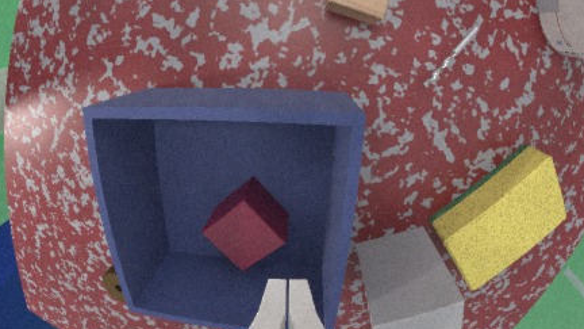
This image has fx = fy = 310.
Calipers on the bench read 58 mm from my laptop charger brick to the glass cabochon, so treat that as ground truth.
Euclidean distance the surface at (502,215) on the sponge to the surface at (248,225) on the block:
175 mm
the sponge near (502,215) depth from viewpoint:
186 mm
